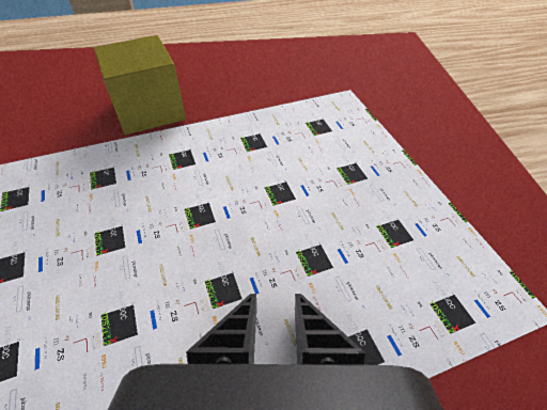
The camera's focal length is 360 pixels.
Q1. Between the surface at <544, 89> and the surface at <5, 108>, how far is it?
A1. 0.441 m

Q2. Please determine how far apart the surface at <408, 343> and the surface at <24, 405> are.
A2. 0.169 m

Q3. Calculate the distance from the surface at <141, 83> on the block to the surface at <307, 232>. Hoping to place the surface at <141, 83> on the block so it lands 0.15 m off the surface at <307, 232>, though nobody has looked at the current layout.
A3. 0.146 m

